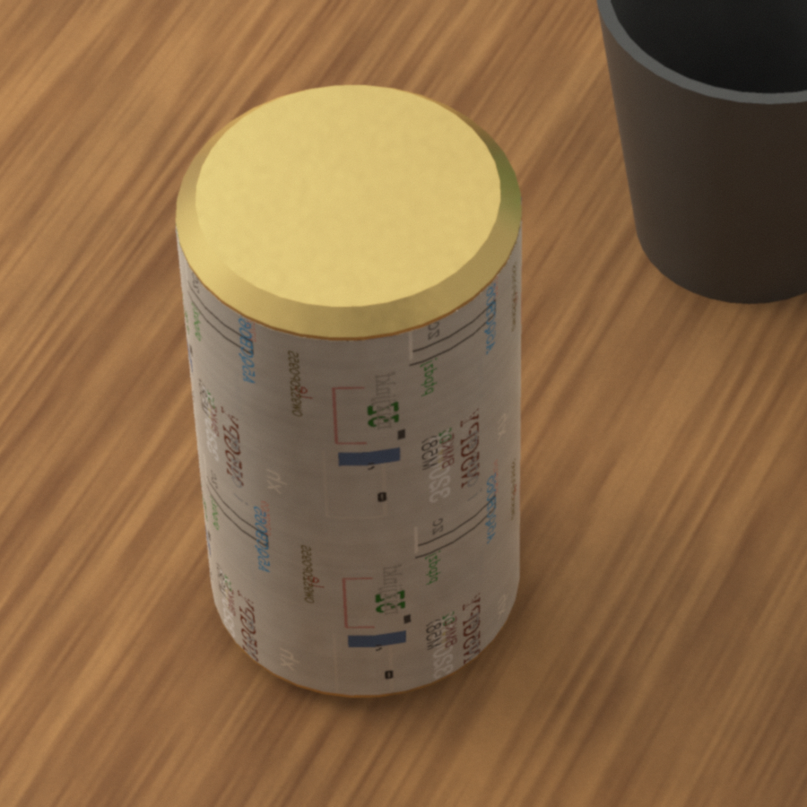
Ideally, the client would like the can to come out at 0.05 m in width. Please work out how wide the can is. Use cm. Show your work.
Depth ≈ 71.9 cm
Edge pixels: (192, 391), (520, 391)
Span in the image = 520 - 192 = 328 px
Focal length ≈ 3650 px
Physical span = depth * span in the image / focal length = 71.9 * 328 / 3650 = 6.5 cm
